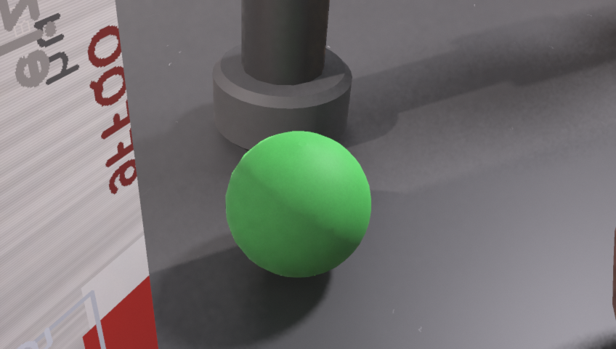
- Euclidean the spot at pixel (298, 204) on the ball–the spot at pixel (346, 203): 18 mm
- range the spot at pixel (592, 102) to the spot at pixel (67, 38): 339 mm
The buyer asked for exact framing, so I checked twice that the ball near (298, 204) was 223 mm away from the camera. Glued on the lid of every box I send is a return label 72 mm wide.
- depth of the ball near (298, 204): 223 mm
